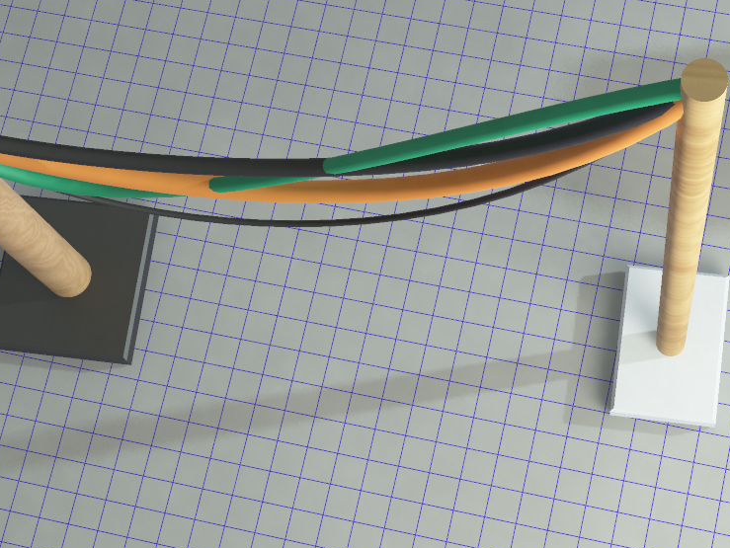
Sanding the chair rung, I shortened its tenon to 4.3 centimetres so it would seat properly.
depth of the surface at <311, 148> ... 110.2 centimetres.
